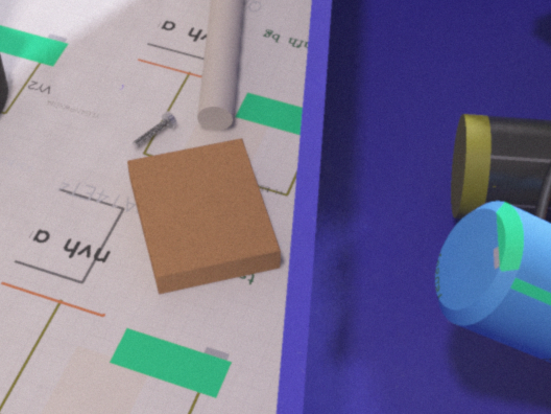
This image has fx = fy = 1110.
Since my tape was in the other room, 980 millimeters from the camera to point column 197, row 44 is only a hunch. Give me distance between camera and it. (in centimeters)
83.7 centimeters
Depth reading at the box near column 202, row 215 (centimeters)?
71.2 centimeters
